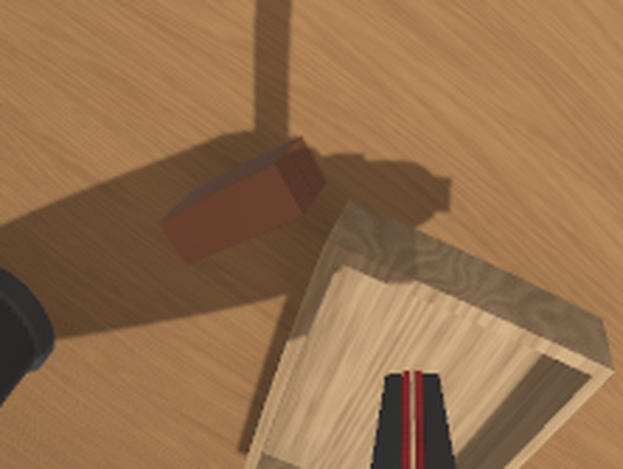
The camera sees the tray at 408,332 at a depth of 27.5 cm.
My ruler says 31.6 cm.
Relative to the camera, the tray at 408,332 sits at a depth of 31.6 cm.
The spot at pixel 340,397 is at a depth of 36 cm.
